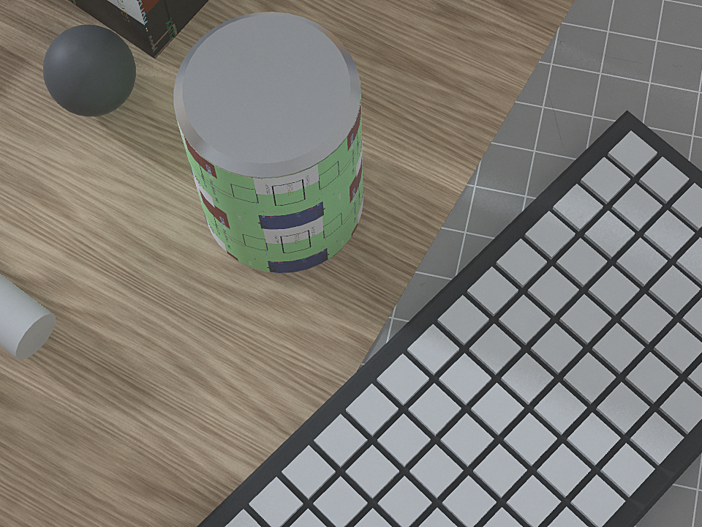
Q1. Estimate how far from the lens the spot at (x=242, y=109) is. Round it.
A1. 53 centimeters.

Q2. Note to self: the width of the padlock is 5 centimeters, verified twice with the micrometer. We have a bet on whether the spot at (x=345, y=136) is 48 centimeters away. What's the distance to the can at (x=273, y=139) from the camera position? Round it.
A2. 52 centimeters.

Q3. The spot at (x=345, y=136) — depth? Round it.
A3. 53 centimeters.

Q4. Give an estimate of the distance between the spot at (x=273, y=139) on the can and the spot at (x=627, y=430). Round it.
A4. 20 centimeters.

